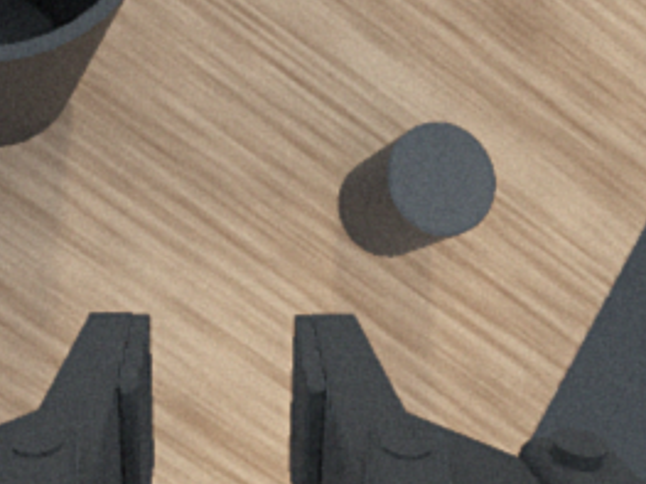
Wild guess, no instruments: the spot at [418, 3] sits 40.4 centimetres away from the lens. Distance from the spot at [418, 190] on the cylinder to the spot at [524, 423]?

About 9.5 centimetres, straight-line.

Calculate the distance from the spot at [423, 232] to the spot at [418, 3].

It comes to 9.8 centimetres.

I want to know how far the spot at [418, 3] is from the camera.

Approximately 30.8 centimetres.

